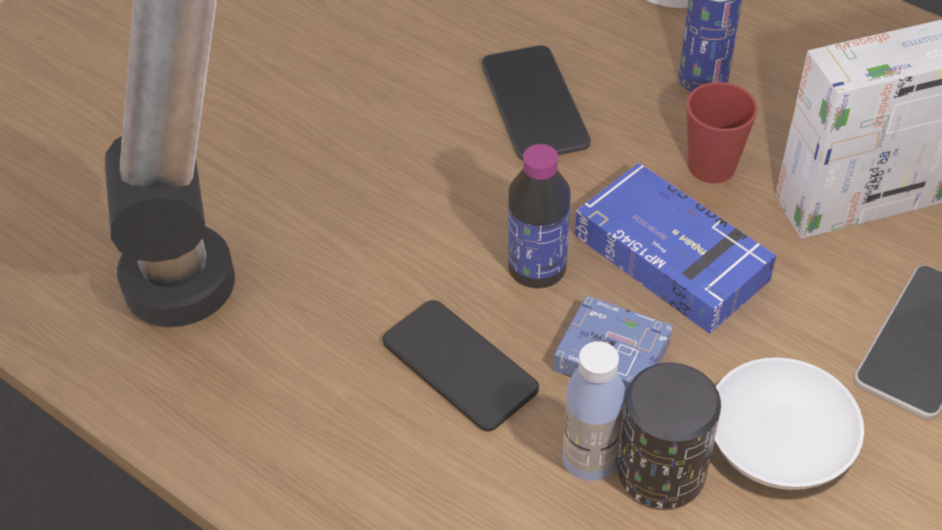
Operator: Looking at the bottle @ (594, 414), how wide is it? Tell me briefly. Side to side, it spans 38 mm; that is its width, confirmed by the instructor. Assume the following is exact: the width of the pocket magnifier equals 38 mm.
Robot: The width of the bottle @ (594, 414) is 38 mm.
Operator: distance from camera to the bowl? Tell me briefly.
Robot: The bowl has a depth from the camera of 1001 mm.
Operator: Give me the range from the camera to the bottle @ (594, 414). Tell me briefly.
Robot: Measured from the camera, the bottle @ (594, 414) is 911 mm away.
